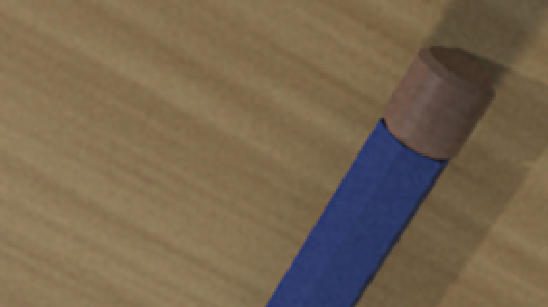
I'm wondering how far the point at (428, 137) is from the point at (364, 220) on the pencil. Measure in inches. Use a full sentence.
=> The direct distance between the point at (364, 220) on the pencil and the point at (428, 137) works out to 0.5 inches.
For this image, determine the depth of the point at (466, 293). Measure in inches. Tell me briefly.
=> The camera depth at the point at (466, 293) is 6.8 inches.
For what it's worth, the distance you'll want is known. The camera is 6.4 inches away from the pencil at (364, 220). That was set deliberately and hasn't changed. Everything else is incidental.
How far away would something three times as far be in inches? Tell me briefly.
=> Going by the figure you gave, it's 19.2 inches.
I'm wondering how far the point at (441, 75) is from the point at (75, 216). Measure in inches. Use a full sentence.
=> The direct distance between the point at (75, 216) and the point at (441, 75) works out to 2.2 inches.
